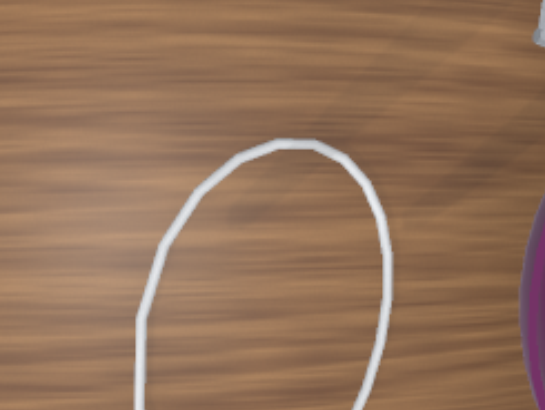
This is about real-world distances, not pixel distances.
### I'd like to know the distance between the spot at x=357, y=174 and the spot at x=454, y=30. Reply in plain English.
About 58 millimeters apart.

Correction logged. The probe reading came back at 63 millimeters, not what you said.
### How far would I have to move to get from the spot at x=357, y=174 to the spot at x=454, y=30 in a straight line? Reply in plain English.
I'll go with the given 63 millimeters.

